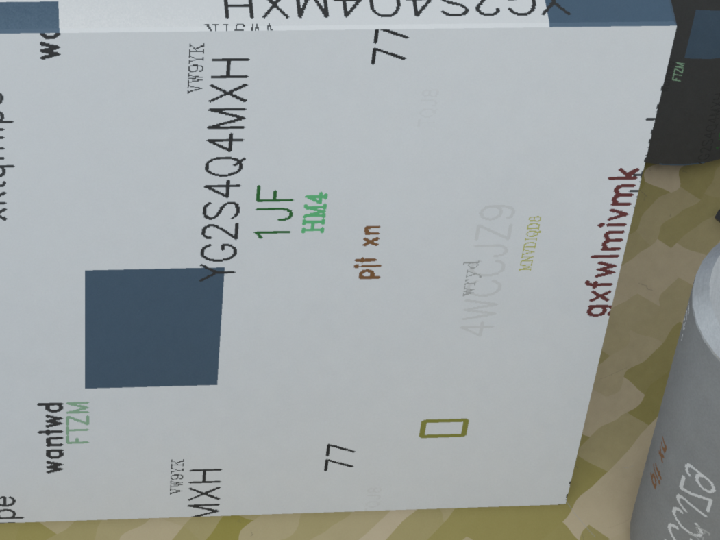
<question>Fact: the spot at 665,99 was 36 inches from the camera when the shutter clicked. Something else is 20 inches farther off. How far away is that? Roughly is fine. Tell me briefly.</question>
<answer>That comes to 56 inches.</answer>
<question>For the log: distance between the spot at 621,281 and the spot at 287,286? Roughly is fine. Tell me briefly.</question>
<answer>It comes to 7 inches.</answer>
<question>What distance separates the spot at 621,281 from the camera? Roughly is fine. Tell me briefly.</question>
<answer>36 inches from the camera.</answer>
